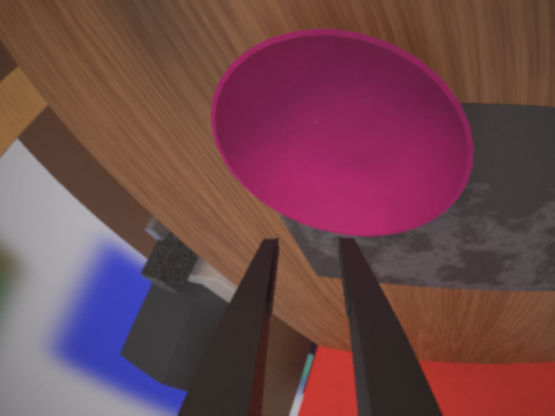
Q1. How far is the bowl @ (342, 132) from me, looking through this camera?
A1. 7.4 inches

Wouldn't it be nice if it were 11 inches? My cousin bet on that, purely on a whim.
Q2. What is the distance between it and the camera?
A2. 7.4 inches

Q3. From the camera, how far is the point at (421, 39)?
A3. 4.8 inches

